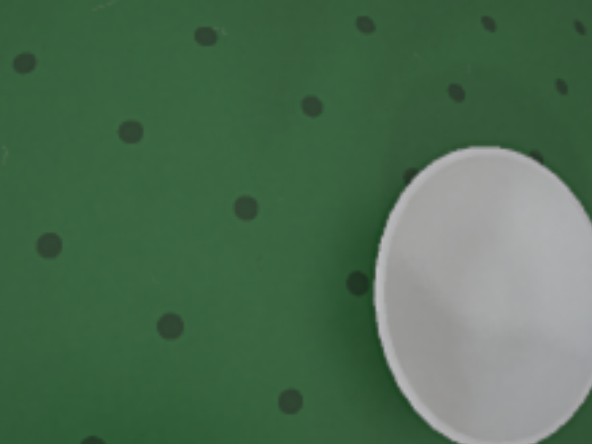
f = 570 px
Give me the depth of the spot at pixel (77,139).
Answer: around 17.3 cm
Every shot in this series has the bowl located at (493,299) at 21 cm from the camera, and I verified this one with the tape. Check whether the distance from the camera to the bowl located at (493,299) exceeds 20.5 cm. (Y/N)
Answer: Y
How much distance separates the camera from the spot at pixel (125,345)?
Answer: around 17.1 cm
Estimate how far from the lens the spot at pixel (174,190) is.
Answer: around 18.6 cm
